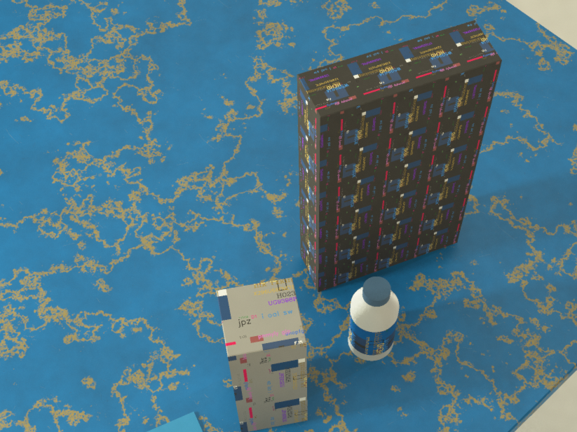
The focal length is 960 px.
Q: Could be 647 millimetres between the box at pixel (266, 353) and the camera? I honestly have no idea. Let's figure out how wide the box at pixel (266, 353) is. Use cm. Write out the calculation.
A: Depth ≈ 90.6 cm
Endpoints: (228, 361), (305, 348)
Size in the image = √((305 − 228)² + (361 − 348)²) = 78 px
Physical size = depth × size in the image / focal length = 90.6 × 78 / 960 = 7.4 cm
